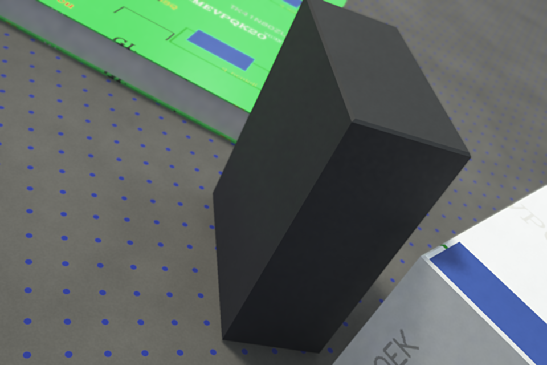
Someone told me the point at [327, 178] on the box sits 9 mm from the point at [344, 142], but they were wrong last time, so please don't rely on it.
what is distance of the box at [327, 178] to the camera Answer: 166 mm
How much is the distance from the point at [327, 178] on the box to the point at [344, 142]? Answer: 13 mm
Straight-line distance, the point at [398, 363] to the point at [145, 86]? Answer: 186 mm
